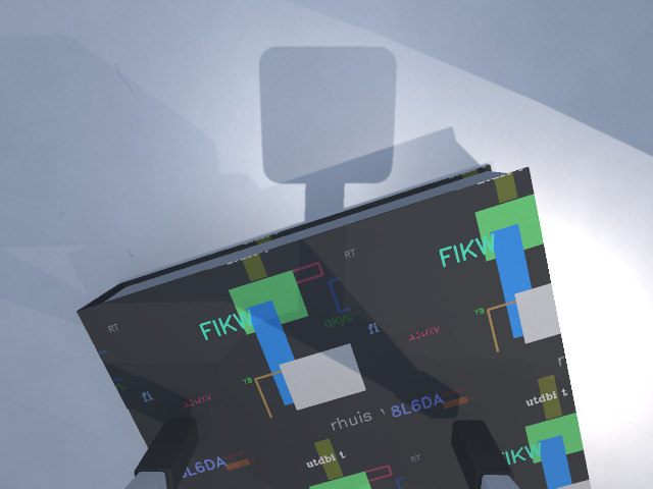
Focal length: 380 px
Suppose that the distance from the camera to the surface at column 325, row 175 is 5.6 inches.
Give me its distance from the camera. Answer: 5.6 inches
